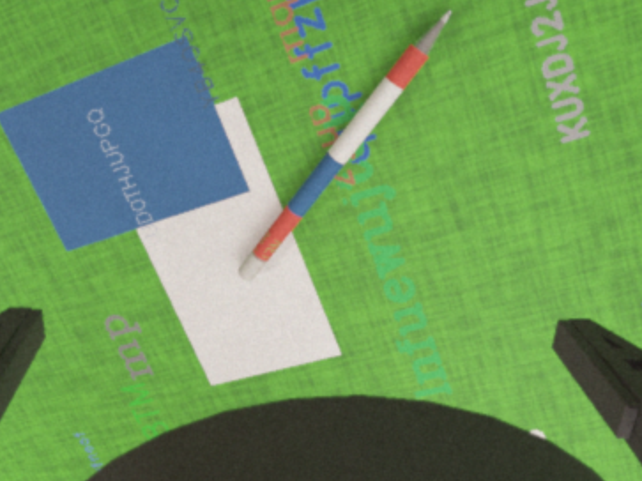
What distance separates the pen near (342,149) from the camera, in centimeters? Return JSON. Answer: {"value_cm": 21.9}
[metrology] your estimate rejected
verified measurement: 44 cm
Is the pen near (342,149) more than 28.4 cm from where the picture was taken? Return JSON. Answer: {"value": true}
